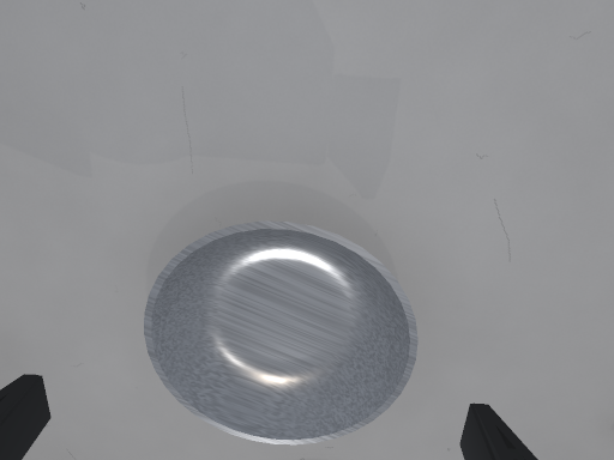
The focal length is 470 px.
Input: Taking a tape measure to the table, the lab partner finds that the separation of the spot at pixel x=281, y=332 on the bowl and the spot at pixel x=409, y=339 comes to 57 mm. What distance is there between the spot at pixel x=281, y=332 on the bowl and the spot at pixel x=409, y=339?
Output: 57 mm
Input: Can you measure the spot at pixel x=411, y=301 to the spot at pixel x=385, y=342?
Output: 21 mm
